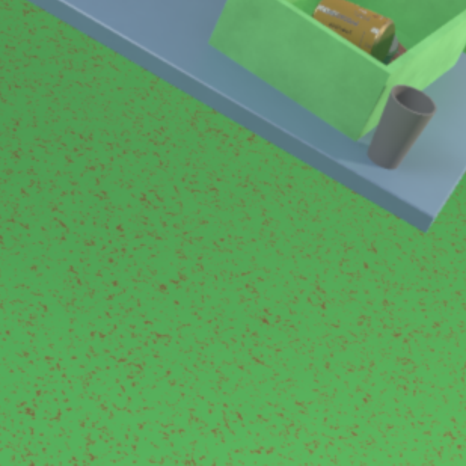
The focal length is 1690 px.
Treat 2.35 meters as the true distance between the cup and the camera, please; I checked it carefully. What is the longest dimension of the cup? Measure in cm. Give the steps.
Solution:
Distance from the camera = 235.0 cm (given)
Endpoints: (380, 166), (418, 89)
Apparent size = sqrt((418 - 380)^2 + (166 - 89)^2) = 86 px
Real size = distance from the camera * apparent size / focal length = 235.0 * 86 / 1690 = 12.0 cm
